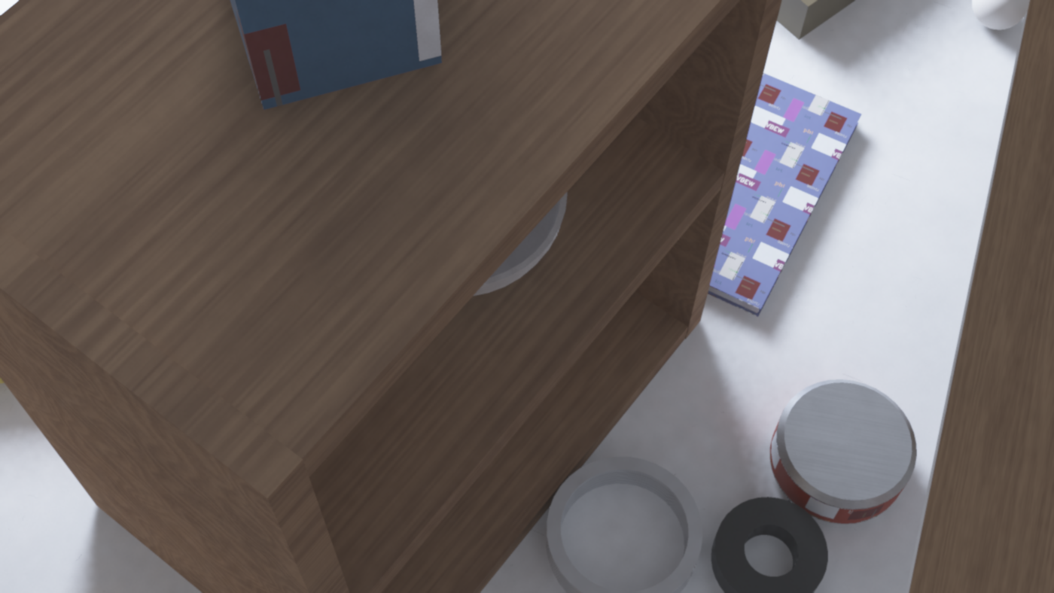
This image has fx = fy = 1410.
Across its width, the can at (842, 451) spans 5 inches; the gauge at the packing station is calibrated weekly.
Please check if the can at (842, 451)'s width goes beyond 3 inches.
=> Yes
